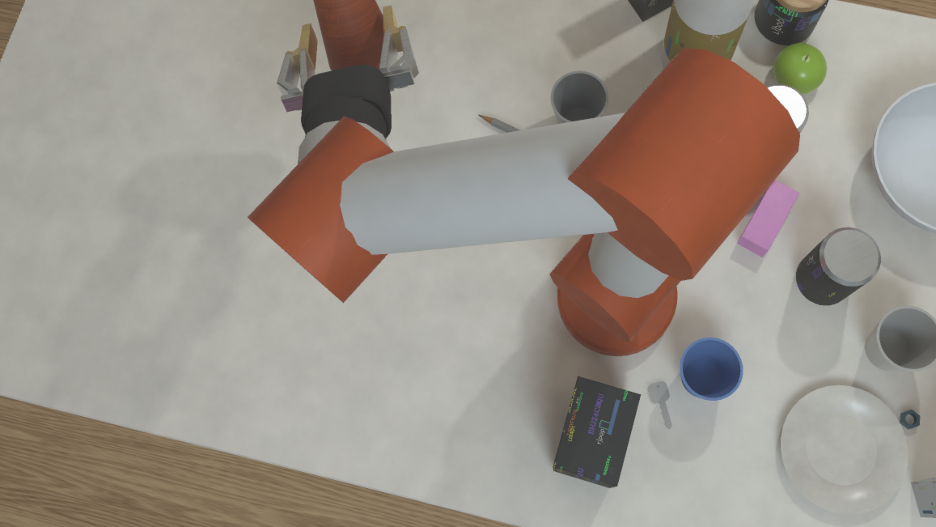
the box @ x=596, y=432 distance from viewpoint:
39.7 inches
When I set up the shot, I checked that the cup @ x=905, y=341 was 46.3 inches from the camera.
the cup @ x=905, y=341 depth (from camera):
46.3 inches
